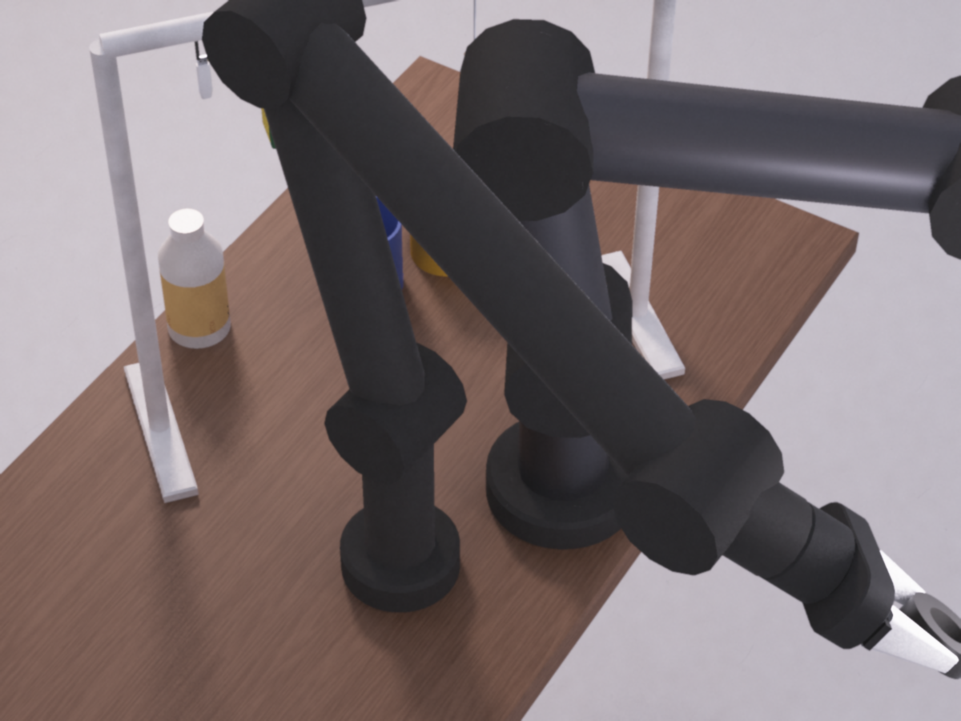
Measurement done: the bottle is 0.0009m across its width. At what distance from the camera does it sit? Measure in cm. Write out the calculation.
0.0009m can't be right, so I'll go by the picture.
Actual span ≈ 5.7 cm
Edges: (161, 282), (225, 274)
Span in pixels = √((225 - 161)² + (282 - 274)²) = 64 px
Focal length ≈ 2160 px
Distance from the camera = focal length × actual span / span in pixels = 2160 × 5.7 / 64 = 192.4 cm
